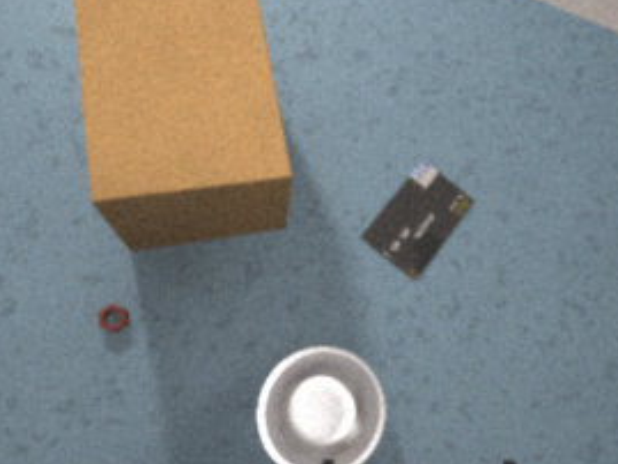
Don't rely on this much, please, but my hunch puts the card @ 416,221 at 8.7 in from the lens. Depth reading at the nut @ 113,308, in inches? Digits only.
15.5
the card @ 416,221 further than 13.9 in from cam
Yes.
